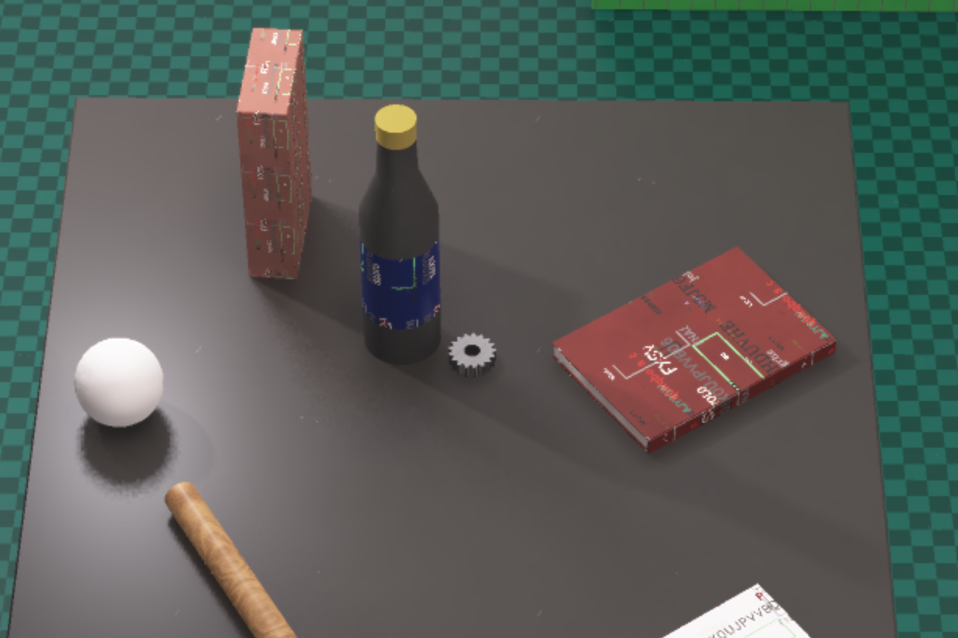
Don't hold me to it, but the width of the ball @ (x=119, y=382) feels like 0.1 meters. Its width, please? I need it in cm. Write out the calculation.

Depth ≈ 261.1 cm
Edge pixels: (75, 382), (163, 382)
Apparent span = 163 - 75 = 88 px
Focal length ≈ 3490 px
Real span = depth × apparent span / focal length = 261.1 × 88 / 3490 = 6.6 cm
